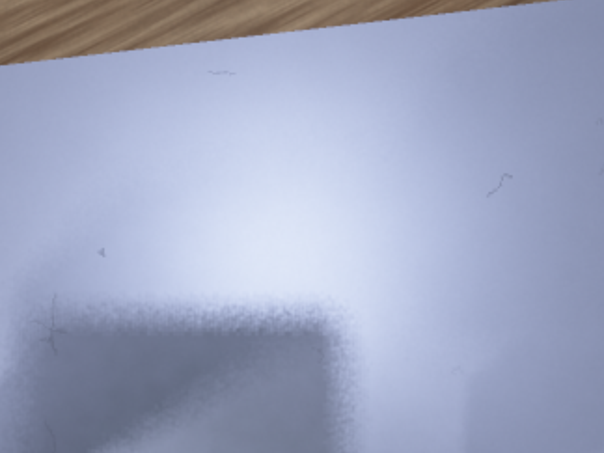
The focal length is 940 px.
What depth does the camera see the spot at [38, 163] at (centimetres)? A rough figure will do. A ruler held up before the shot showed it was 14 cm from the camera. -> 14 cm
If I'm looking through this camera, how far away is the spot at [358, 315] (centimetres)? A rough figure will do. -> 14 cm
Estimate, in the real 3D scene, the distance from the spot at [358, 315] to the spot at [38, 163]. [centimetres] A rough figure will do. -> 5 cm
